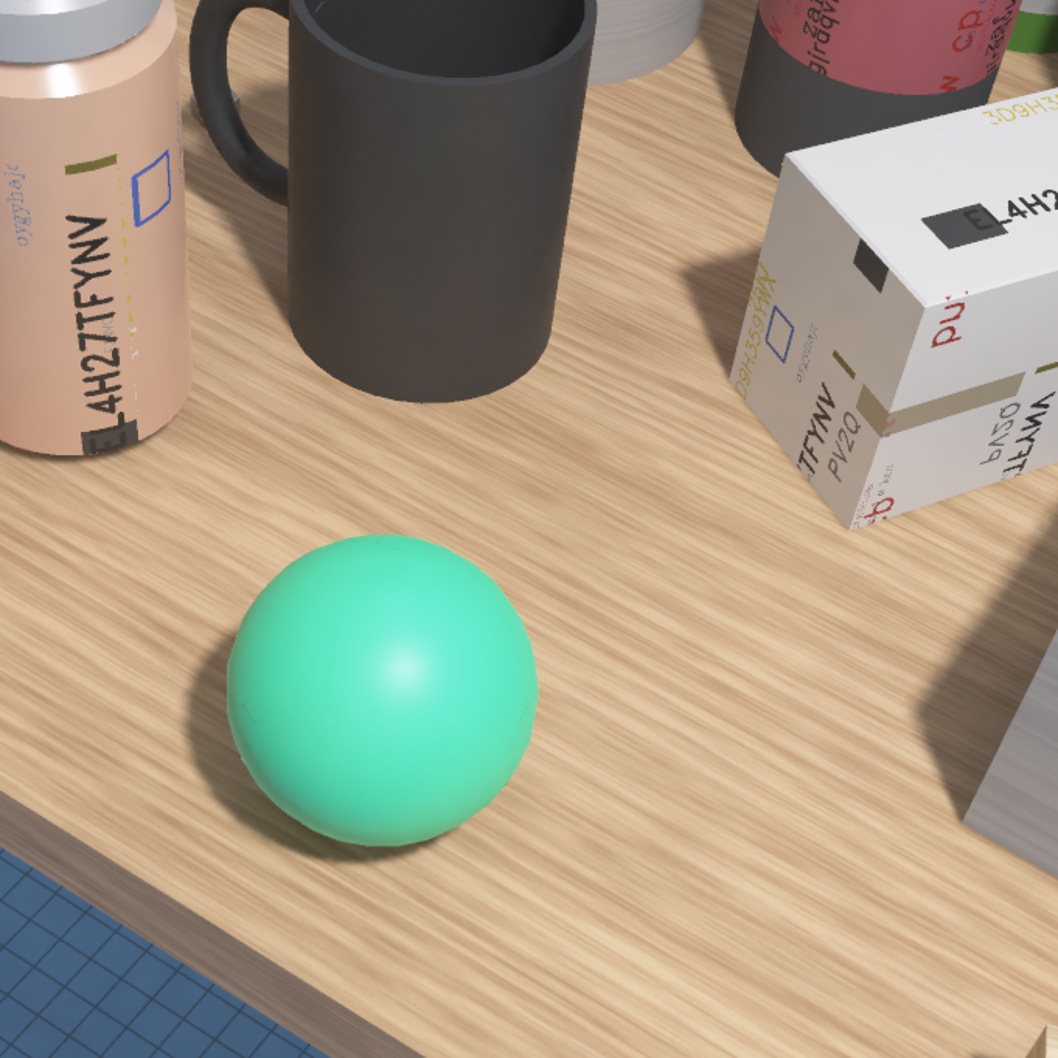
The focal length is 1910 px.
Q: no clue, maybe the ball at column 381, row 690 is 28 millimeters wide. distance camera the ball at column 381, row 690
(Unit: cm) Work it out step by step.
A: Physical size ≈ 6.4 cm
Opposite edges: (227, 690), (538, 690)
Apparent size = 538 - 227 = 311 px
Distance = focal length * physical size / apparent size = 1910 * 6.4 / 311 = 39.3 cm
